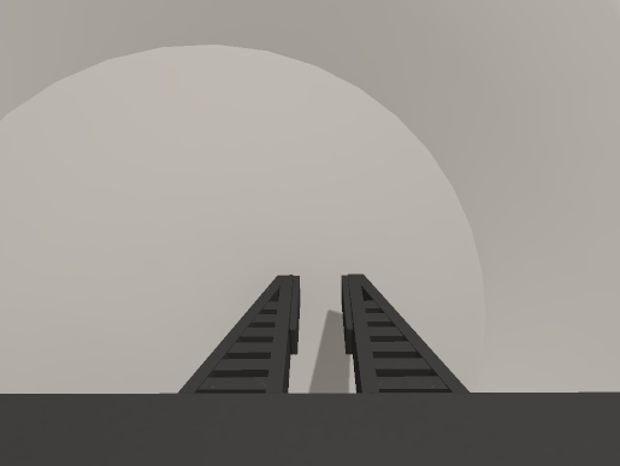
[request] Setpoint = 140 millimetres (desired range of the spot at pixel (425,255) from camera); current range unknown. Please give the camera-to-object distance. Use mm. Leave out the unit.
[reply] 105
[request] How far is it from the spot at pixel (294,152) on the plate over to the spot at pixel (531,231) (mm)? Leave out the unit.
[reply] 57
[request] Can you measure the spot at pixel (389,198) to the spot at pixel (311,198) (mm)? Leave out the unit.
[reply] 18
